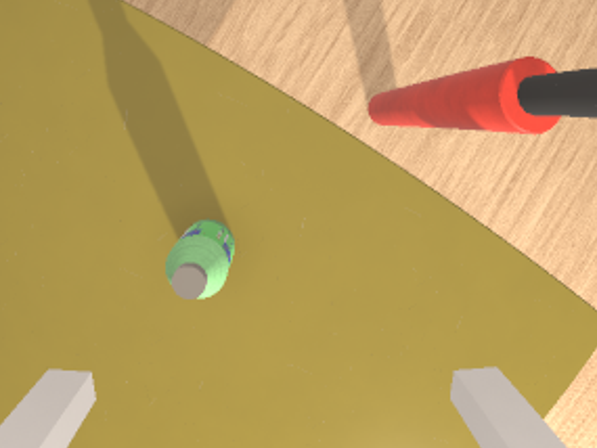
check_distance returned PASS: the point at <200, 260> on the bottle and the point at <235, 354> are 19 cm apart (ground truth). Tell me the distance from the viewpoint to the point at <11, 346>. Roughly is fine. 57 cm
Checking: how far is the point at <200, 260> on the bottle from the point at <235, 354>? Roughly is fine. 19 cm
